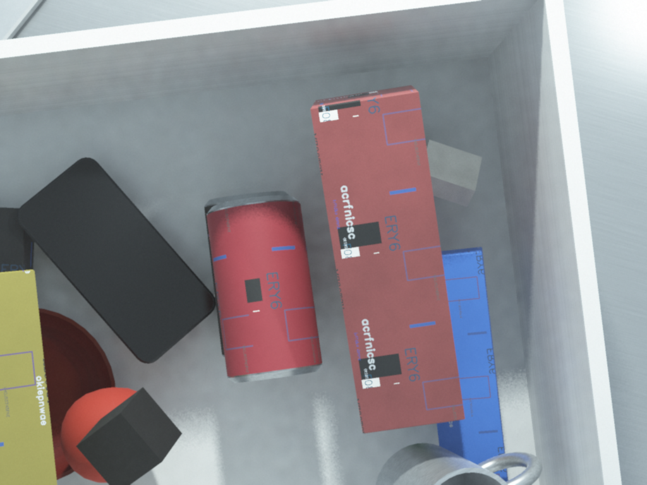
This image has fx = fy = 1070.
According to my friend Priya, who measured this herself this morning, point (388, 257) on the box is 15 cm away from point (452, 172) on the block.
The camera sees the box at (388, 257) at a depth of 73 cm.
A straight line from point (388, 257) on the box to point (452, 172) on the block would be 15 cm long.
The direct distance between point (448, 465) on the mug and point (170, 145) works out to 37 cm.
